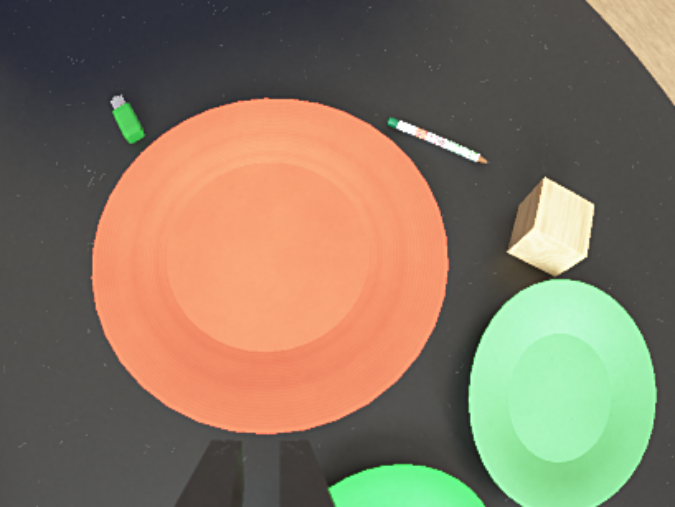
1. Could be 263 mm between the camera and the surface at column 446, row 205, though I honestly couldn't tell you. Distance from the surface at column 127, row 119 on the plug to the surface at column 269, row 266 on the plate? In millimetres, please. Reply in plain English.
~181 mm
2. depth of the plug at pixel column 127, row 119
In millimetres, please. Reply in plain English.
The depth is 334 mm.
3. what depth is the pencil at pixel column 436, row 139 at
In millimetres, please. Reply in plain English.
The camera is 351 mm from the pencil at pixel column 436, row 139.
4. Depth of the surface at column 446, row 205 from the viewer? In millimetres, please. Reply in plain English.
Roughly 337 mm.
